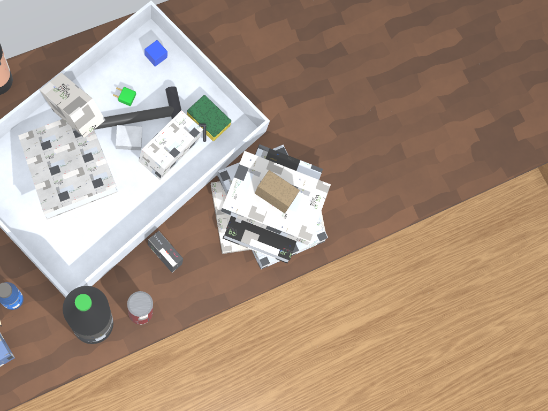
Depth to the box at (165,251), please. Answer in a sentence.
Relative to the camera, the box at (165,251) sits at a depth of 1.93 m.
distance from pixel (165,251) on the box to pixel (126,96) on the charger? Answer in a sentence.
As the crow flies, pixel (165,251) on the box to pixel (126,96) on the charger is 0.39 m.
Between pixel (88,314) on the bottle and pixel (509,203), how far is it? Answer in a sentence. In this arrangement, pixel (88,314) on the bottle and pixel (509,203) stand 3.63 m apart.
The Euclidean distance from pixel (88,314) on the bottle to pixel (509,203) measures 3.63 m.
